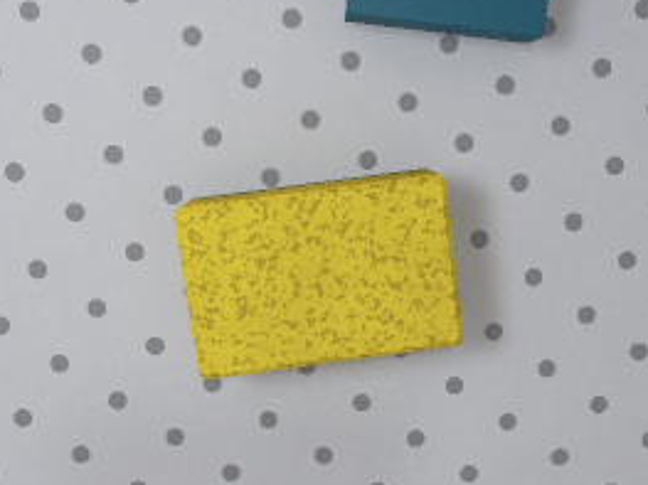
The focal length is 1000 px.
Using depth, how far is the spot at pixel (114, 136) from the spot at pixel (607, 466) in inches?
9.1
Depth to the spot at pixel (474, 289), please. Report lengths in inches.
15.1
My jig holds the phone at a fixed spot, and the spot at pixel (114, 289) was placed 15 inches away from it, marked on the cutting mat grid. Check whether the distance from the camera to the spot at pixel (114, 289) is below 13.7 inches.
no
